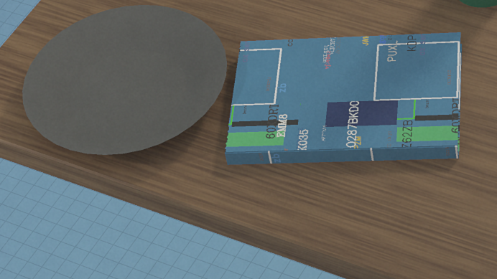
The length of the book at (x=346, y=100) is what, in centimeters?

21cm

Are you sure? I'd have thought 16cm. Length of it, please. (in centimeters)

21cm

